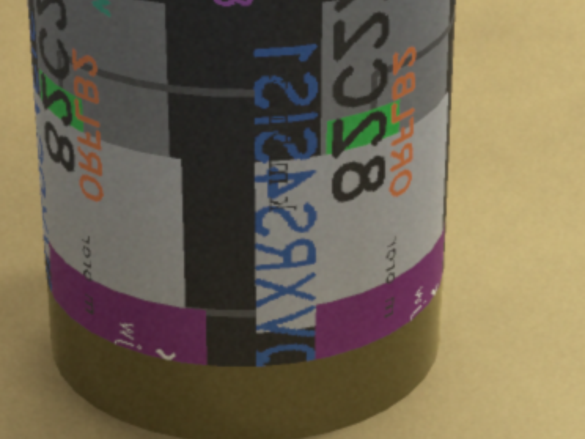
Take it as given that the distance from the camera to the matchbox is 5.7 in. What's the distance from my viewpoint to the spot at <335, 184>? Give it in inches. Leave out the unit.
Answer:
12
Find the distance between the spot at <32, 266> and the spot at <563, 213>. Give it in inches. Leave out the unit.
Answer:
4
